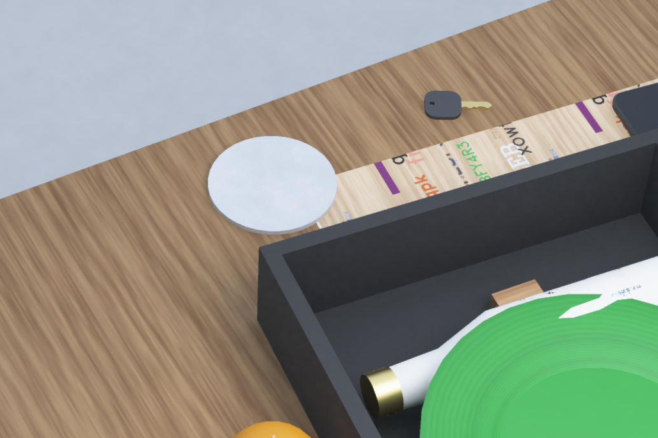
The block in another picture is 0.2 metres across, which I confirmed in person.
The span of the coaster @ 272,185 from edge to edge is 0.09 metres.
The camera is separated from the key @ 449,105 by 1.59 metres.
